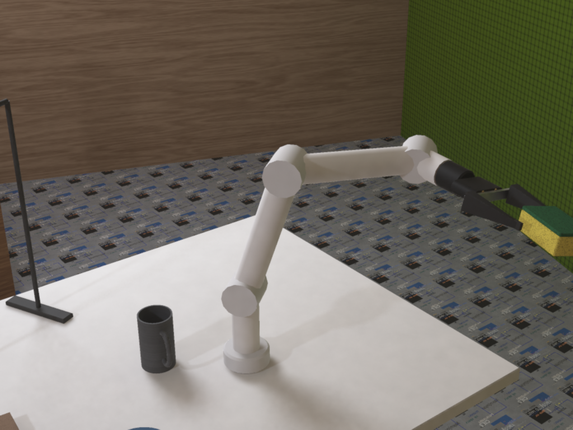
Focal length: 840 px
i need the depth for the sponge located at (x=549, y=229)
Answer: Around 4.3 ft.
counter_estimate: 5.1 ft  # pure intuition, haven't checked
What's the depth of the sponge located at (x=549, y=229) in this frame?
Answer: Around 4.3 ft.
